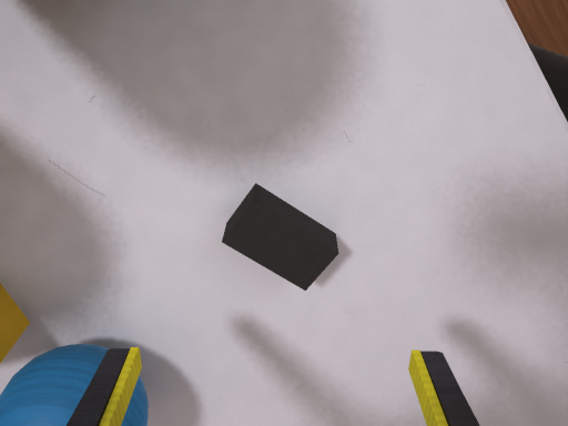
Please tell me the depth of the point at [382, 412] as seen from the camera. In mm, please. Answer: It's 227 millimeters away.
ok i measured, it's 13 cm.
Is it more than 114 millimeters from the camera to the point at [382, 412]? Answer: yes
